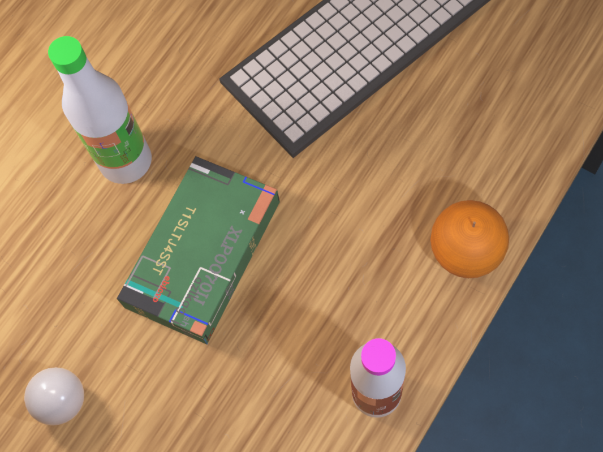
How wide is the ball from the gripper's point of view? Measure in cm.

5.6cm

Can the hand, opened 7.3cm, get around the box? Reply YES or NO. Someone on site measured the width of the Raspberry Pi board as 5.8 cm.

NO

